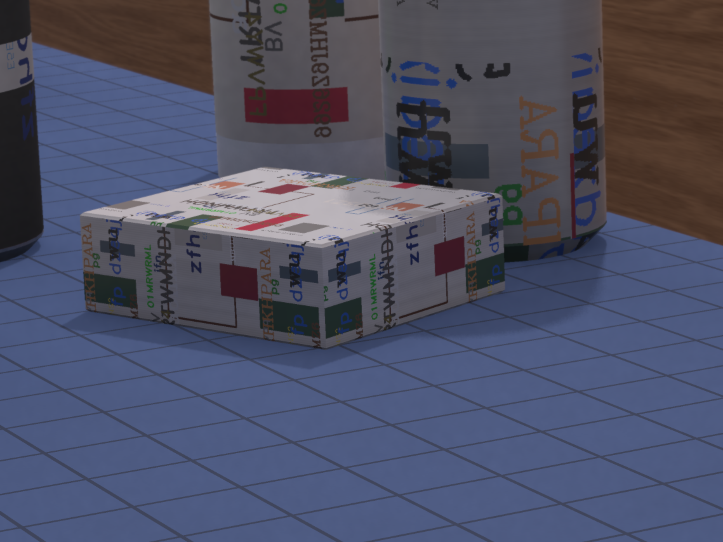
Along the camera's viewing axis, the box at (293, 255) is 79 cm out.
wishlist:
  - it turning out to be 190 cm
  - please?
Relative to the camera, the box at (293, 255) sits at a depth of 79 cm.
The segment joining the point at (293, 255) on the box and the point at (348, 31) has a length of 22 cm.
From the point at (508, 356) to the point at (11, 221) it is 20 cm.
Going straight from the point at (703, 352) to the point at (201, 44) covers 111 cm.
